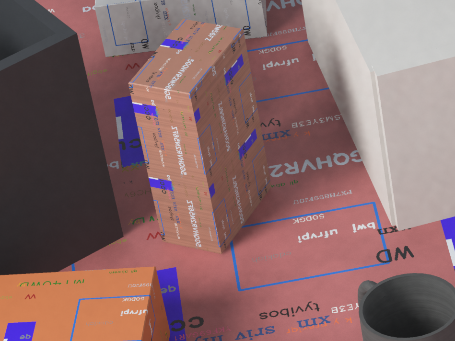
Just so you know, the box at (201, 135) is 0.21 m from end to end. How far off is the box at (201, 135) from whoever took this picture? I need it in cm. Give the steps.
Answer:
Actual size: about 21.0 cm, as given
Edge pixels: (179, 22), (220, 253)
Size in the image = sqrt((220 - 179)^2 + (253 - 22)^2) = 235 px
Focal length: about 2460 px
Distance from the camera = focal length * actual size / size in the image = 2460 * 21.0 / 235 = 219.8 cm
